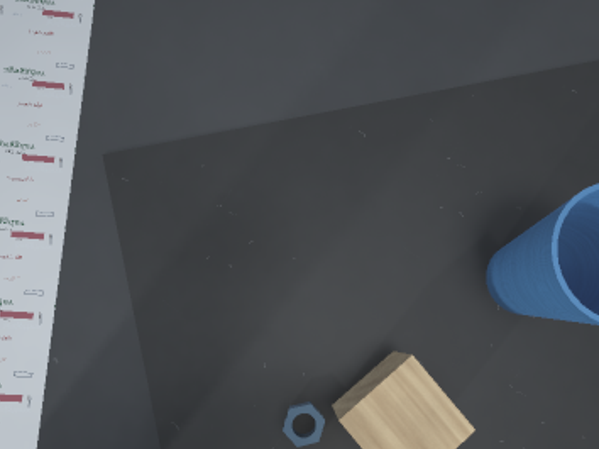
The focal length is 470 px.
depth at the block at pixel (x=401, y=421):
26 centimeters.
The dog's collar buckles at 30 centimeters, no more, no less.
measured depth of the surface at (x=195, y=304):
34 centimeters.
